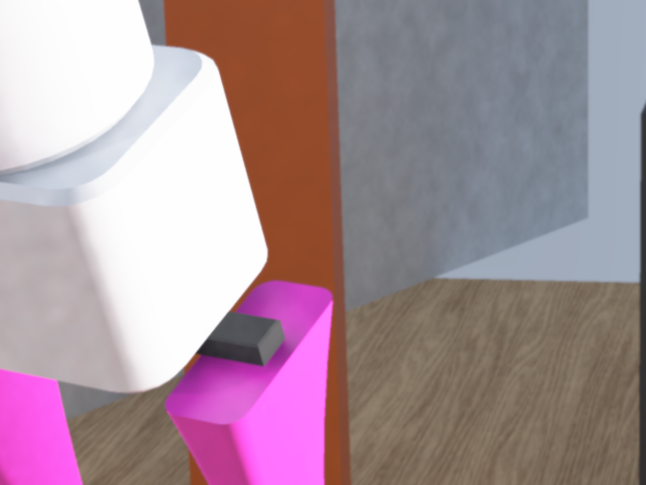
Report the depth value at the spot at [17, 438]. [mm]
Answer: 485 millimetres
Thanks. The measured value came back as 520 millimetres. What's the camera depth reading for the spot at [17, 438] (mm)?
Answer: 520 millimetres
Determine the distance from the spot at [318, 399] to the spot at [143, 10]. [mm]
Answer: 3522 millimetres
